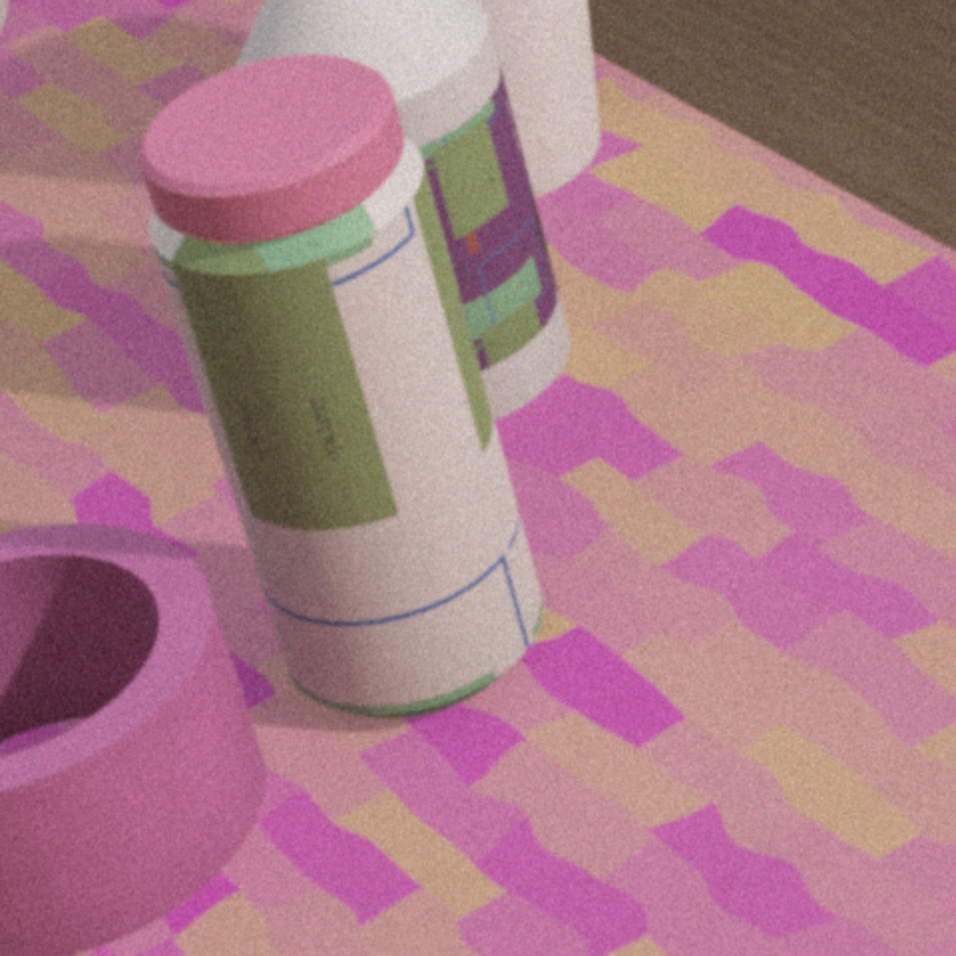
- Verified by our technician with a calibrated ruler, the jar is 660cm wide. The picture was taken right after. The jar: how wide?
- About 6cm, going by the photo. Is 660cm a typo?
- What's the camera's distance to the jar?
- 91.1cm
